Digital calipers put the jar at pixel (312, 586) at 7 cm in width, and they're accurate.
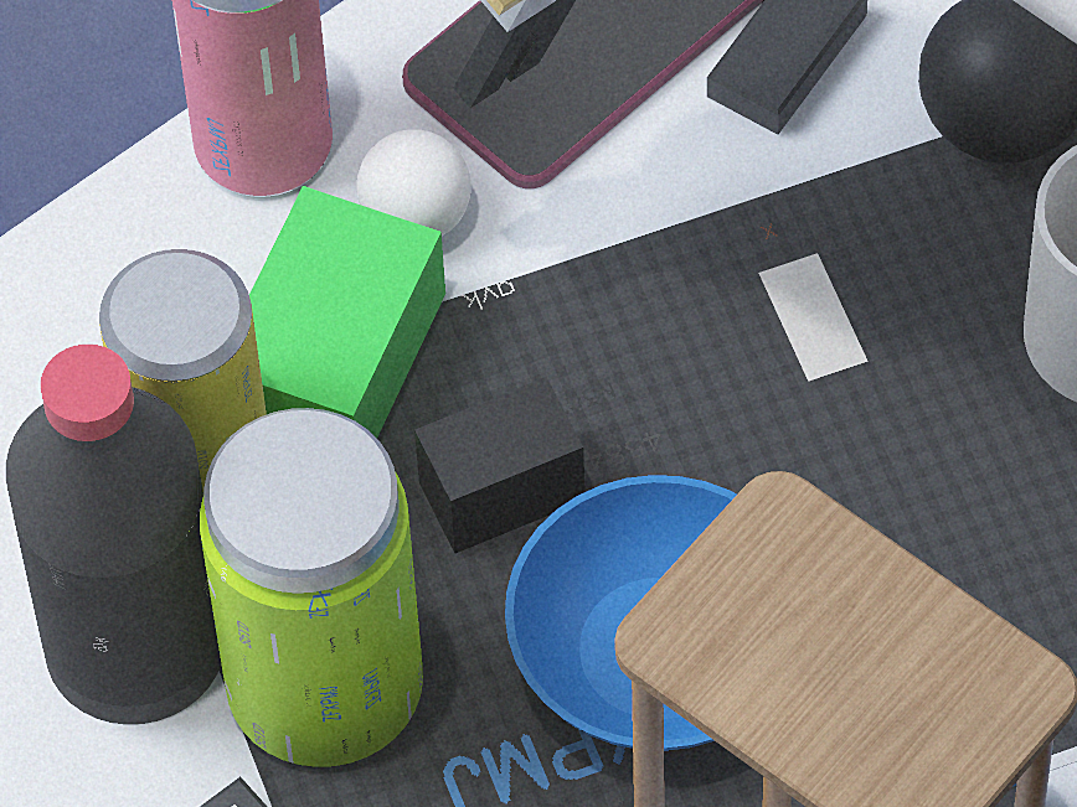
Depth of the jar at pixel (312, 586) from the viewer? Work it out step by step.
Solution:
Actual size = 7.0 cm (given)
Opposite edges: (211, 597), (414, 577)
Apparent size = √((414 − 211)² + (597 − 577)²) = 204 px
Focal length ≈ 5580 px
Distance = focal length × actual size / apparent size = 5580 × 7.0 / 204 = 191.5 cm
